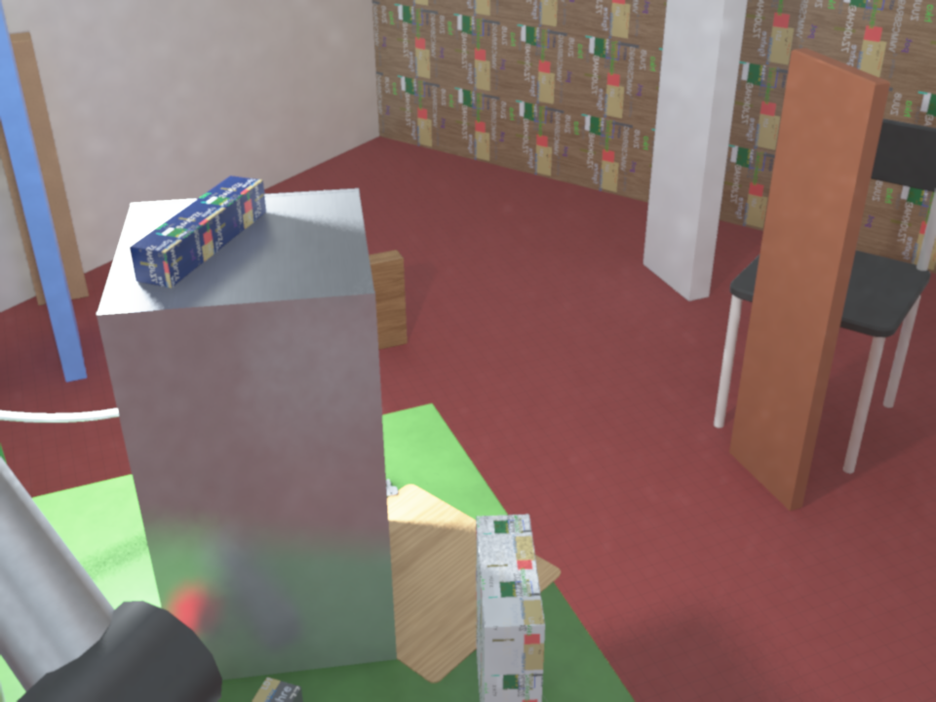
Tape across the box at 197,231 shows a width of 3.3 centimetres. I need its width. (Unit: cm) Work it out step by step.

True size ≈ 3.3 cm (from the question)
So the width is 3.3 cm.
